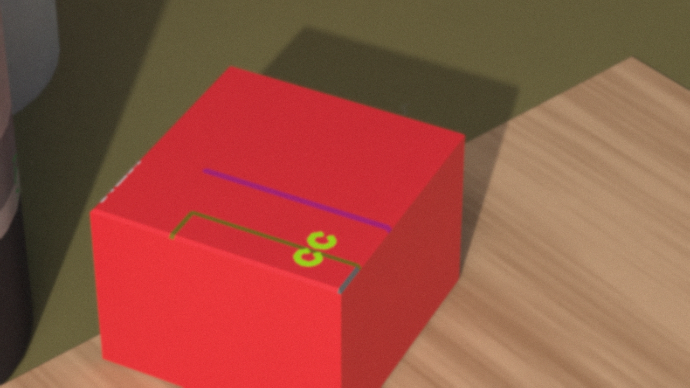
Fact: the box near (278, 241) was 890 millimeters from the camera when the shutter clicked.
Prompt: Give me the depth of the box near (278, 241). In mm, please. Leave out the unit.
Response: 890

